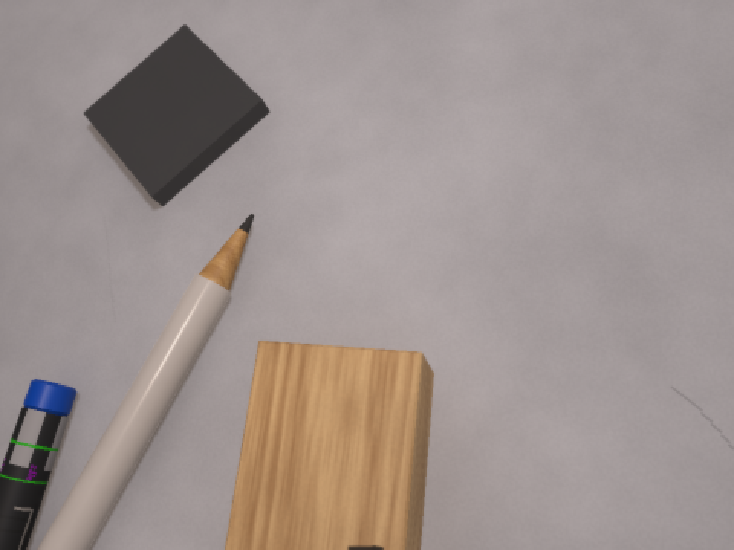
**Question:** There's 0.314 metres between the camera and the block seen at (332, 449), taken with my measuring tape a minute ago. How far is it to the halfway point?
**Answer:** 0.157 metres

